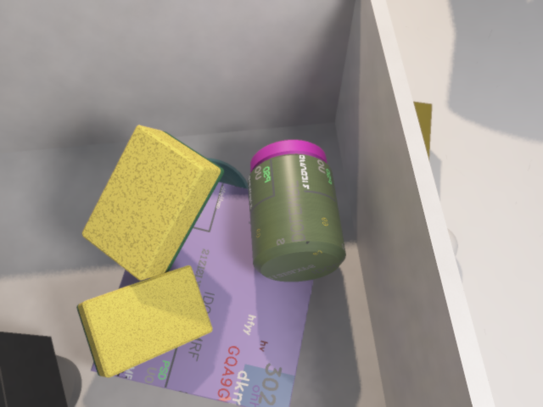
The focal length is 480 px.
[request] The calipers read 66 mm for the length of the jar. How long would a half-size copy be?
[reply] Going by the figure you gave, it's 33 mm.
